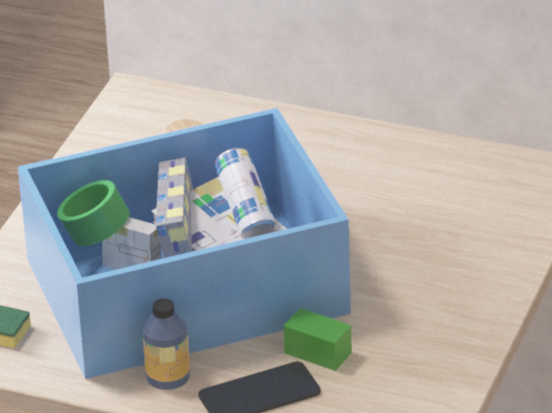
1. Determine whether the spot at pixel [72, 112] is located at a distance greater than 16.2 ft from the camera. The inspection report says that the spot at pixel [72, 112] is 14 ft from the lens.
no
